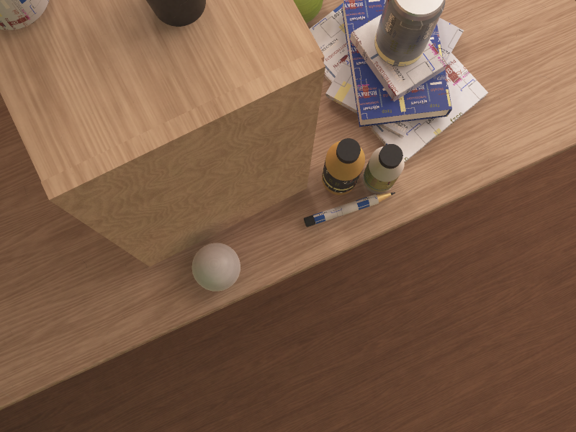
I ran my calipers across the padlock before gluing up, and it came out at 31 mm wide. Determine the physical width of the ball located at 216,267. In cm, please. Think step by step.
Depth ≈ 97.1 cm
Opposite edges: (192, 267), (240, 267)
Span in the image = 240 - 192 = 48 px
Focal length ≈ 720 px
Real span = depth * span in the image / focal length = 97.1 * 48 / 720 = 6.5 cm
